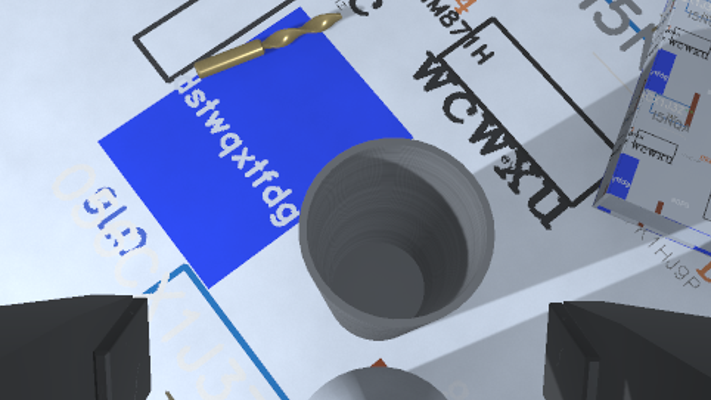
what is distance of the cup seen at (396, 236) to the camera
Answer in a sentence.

It's roughly 406 mm from the lens.

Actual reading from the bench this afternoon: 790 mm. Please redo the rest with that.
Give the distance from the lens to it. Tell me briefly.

Based on your figure, 790 mm.

